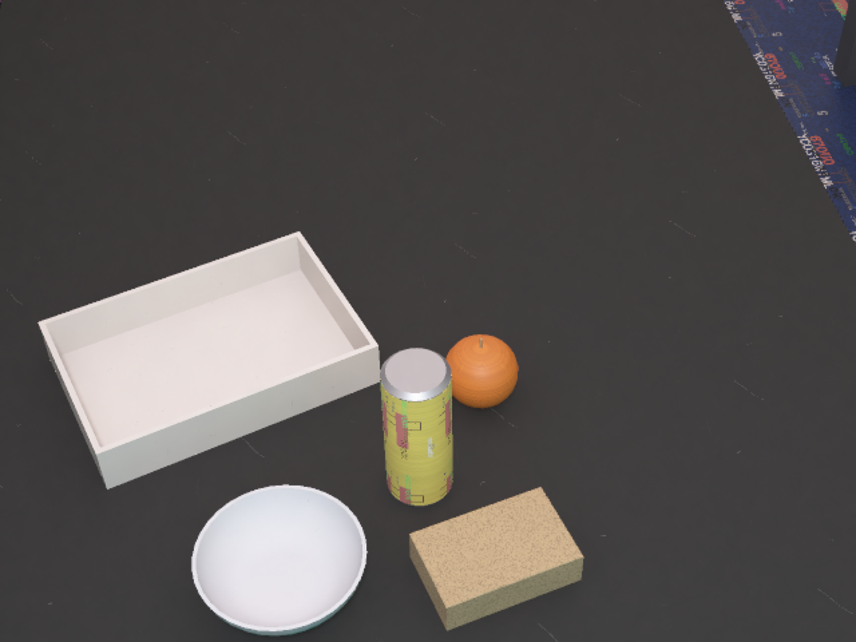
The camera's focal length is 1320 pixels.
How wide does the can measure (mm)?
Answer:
50
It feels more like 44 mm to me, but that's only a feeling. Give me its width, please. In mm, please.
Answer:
50
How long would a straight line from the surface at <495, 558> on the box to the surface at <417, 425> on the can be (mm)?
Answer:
114
